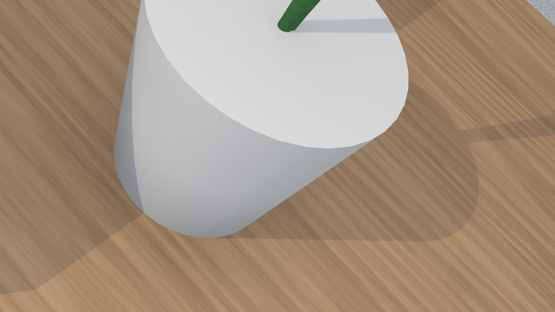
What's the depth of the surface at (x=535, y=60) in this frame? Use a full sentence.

The depth of the surface at (x=535, y=60) is 0.427 m.

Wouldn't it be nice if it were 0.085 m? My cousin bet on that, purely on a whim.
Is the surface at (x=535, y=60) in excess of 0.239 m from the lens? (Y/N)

Y

